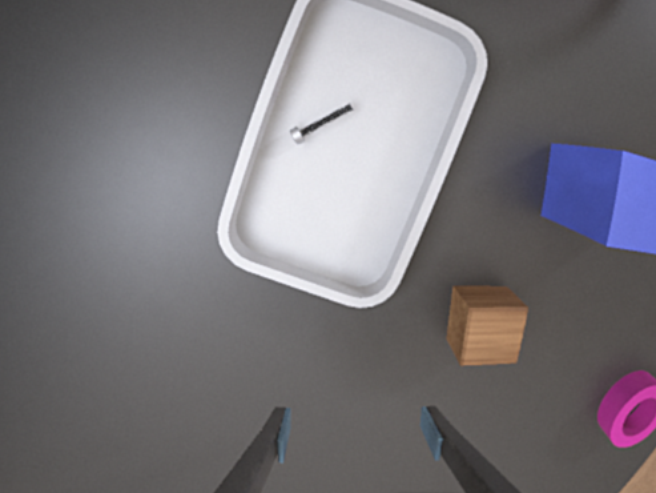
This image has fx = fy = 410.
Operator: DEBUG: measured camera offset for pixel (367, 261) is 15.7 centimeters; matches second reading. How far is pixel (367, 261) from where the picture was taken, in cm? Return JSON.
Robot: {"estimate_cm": 15.7}
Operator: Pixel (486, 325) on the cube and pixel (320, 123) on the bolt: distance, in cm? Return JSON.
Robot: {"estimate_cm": 9.4}
